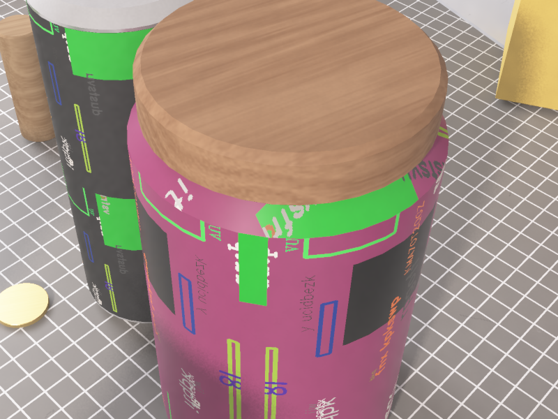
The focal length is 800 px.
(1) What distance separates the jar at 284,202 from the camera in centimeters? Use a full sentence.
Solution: The jar at 284,202 is at a depth of 17.1 cm.
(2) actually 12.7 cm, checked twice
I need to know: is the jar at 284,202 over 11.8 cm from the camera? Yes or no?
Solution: Yes
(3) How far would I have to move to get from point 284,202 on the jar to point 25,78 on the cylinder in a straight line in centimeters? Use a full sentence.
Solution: From point 284,202 on the jar to point 25,78 on the cylinder it is 16.6 cm.
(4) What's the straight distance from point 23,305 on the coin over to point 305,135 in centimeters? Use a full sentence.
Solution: The segment joining point 23,305 on the coin and point 305,135 has a length of 13.5 cm.
